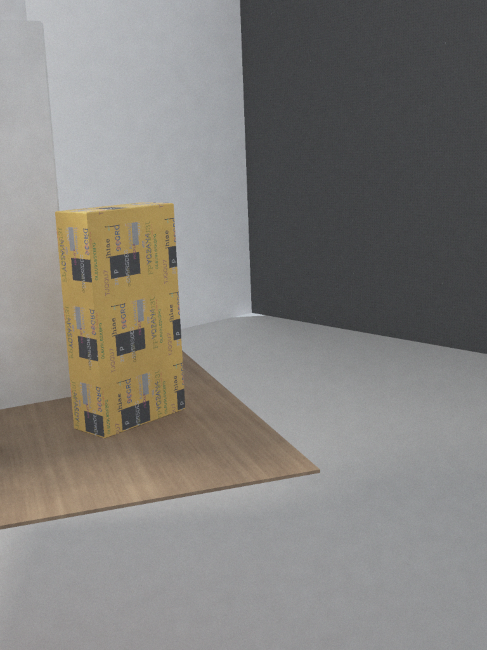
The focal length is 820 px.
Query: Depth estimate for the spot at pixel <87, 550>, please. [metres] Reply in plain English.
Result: Its depth is about 2.354m.
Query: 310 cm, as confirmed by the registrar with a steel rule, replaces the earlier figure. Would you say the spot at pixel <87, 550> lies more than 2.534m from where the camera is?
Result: Yes
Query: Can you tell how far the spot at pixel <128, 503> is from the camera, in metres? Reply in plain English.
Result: That's 0.689m.
